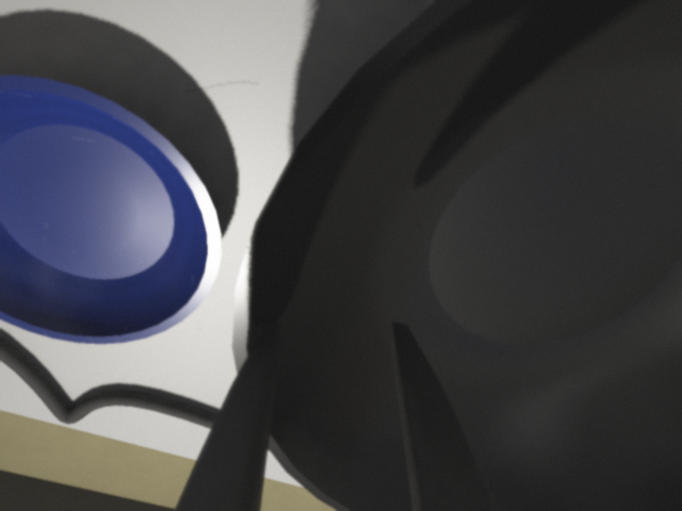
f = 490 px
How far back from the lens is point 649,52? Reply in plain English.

It's roughly 112 mm from the lens.

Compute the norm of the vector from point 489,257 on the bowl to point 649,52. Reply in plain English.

The distance is about 65 mm.

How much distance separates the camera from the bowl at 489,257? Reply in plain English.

Around 150 mm.

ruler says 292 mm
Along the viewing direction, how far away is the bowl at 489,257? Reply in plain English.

The depth is 292 mm.

